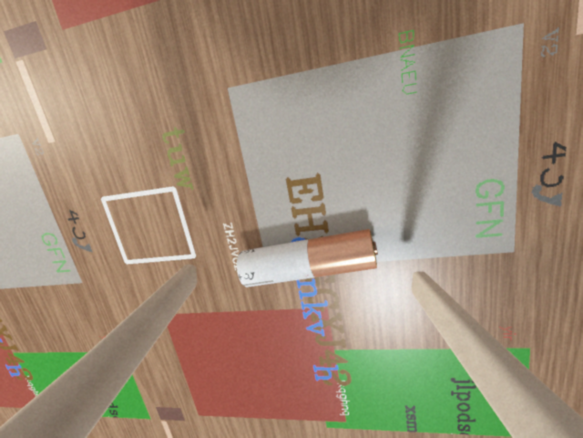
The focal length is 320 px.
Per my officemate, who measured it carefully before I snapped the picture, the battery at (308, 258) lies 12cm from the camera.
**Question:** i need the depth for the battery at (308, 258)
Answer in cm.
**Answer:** The answer is 12cm.

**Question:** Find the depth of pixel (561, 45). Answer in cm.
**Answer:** It's 9.6cm away.

